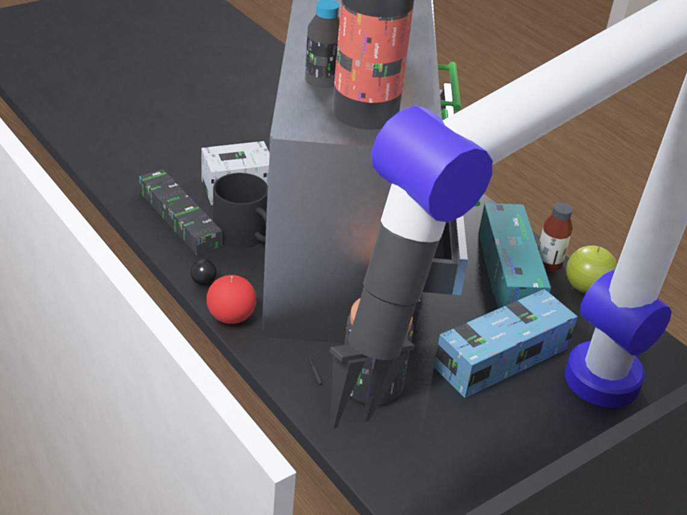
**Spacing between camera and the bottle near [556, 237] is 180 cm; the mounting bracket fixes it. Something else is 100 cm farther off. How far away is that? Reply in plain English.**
Going by the figure you gave, it's 280 cm.

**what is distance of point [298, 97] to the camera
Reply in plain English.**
That's 151 cm.

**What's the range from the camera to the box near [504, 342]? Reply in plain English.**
The depth is 158.1 cm.

